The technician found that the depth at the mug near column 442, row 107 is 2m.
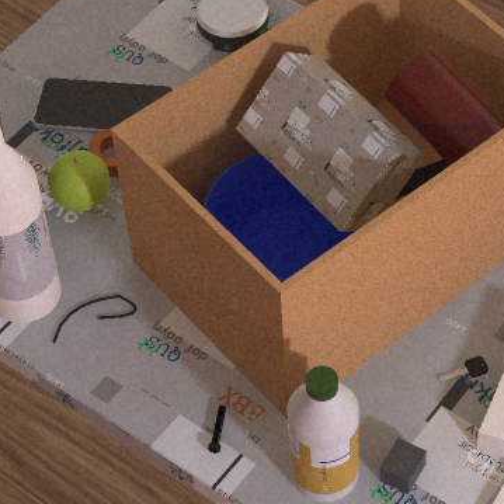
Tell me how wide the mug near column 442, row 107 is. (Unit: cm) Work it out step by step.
Depth ≈ 200.0 cm (as stated)
Edges: (419, 132), (466, 86)
Size in the image = √((466 - 419)² + (132 - 86)²) = 66 px
Focal length ≈ 1830 px
Physical size = depth × size in the image / focal length = 200.0 × 66 / 1830 = 7.2 cm
